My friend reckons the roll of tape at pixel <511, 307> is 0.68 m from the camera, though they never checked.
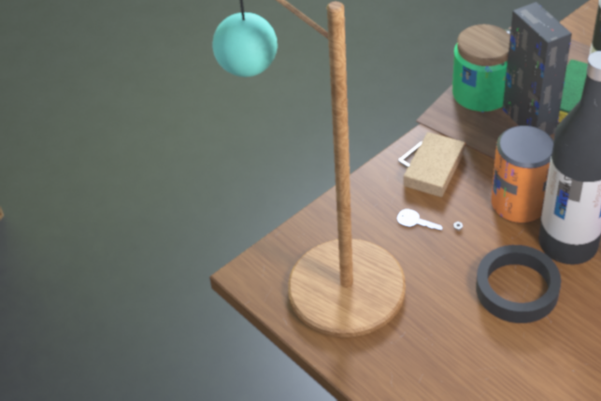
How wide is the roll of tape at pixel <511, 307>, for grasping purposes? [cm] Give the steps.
Depth ≈ 124.2 cm
Edge pixels: (476, 284), (560, 284)
Size in the image = 560 - 476 = 84 px
Focal length ≈ 1040 px
Physical size = depth * size in the image / focal length = 124.2 * 84 / 1040 = 10.0 cm
